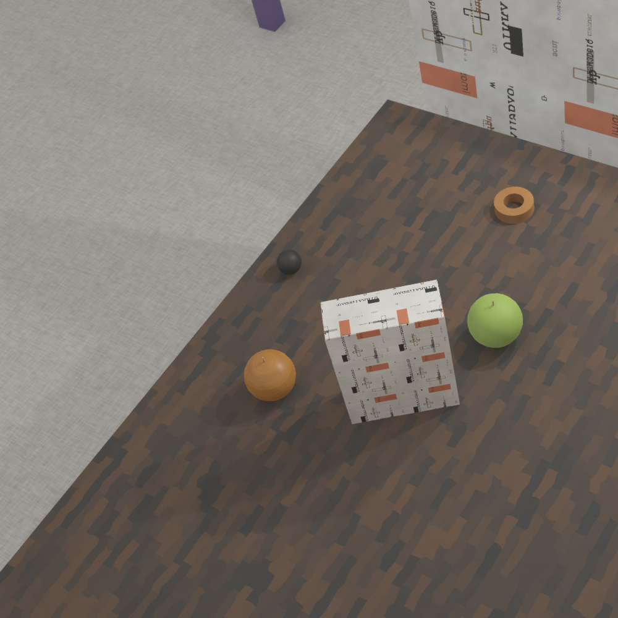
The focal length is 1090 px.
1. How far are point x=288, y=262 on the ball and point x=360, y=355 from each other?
0.33 m.
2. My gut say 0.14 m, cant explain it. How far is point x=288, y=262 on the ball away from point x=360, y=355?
0.33 m.
